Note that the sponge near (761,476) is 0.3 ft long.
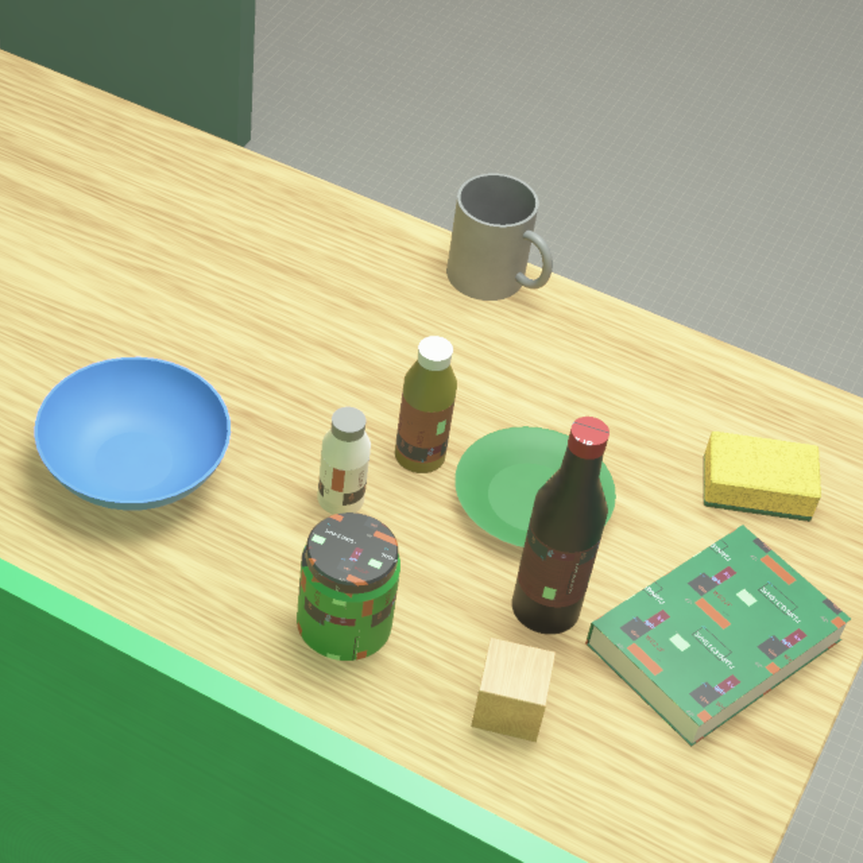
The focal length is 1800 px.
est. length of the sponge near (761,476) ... 0.3 ft
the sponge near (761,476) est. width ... 0.2 ft
